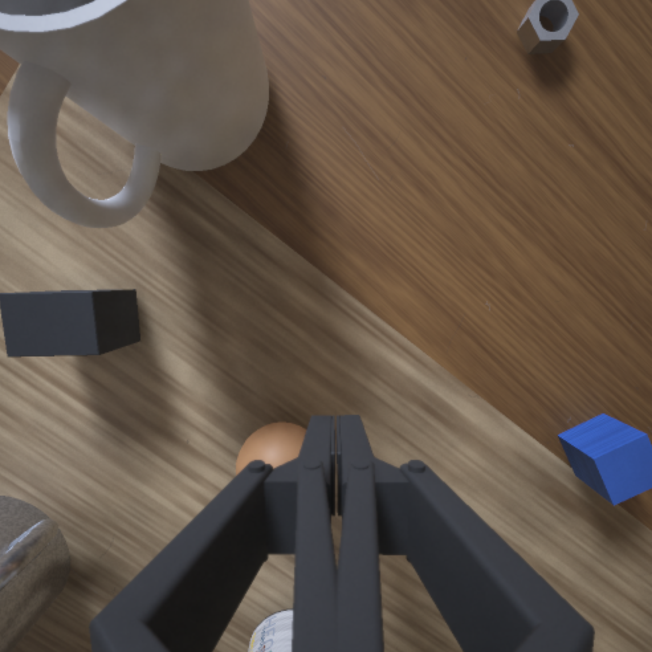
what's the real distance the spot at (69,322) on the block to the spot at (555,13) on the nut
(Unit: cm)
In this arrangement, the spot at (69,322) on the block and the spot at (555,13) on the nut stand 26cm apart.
26 centimetres
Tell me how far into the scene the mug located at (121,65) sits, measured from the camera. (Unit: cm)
9.6 centimetres
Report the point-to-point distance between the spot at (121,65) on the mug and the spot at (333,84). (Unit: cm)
11.2 centimetres
